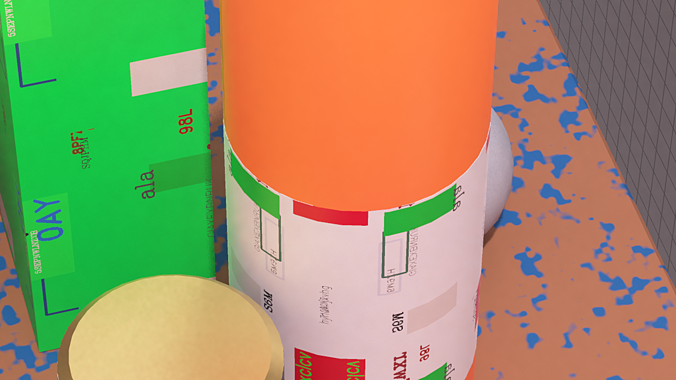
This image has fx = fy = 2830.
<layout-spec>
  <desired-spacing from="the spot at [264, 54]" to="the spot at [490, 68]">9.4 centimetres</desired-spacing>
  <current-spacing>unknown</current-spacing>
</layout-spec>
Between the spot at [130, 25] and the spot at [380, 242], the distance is 11.7 centimetres.
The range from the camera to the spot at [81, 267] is 103.3 centimetres.
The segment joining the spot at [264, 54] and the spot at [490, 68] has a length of 7.8 centimetres.
